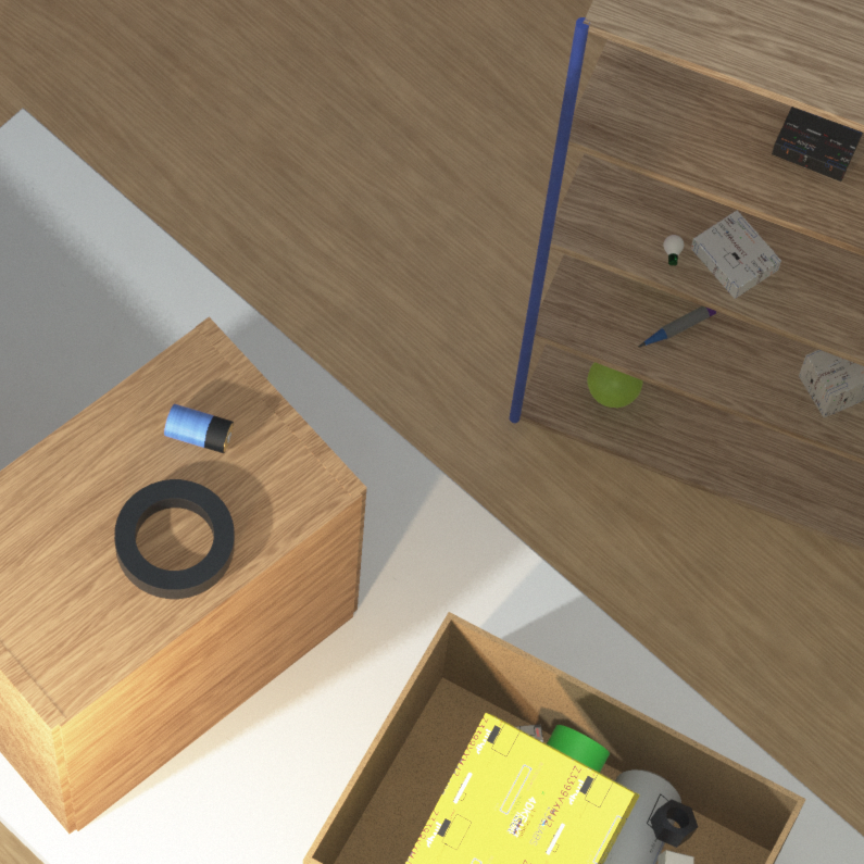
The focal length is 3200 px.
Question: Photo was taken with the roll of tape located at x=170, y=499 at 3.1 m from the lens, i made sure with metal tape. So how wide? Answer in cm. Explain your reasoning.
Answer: Distance: about 310.0 cm, as given
Opposite edges: (114, 539), (234, 539)
Apparent size = 234 - 114 = 120 px
Physical size = distance * apparent size / focal length = 310.0 * 120 / 3200 = 11.6 cm
